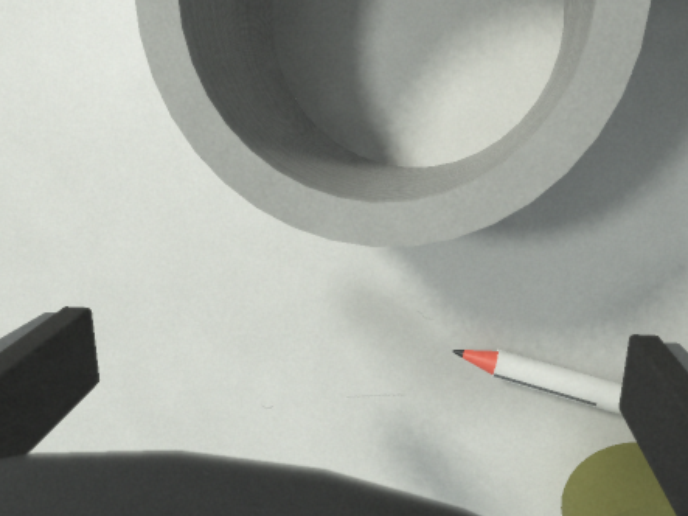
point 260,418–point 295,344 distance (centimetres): 2.9
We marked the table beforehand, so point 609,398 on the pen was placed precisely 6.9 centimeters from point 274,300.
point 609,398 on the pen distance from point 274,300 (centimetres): 6.9
